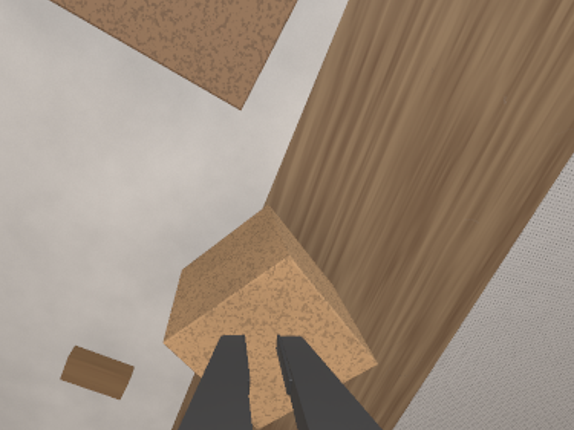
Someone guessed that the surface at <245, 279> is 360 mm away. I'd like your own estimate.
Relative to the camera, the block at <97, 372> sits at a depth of 212 mm.
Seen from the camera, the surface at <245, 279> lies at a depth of 145 mm.
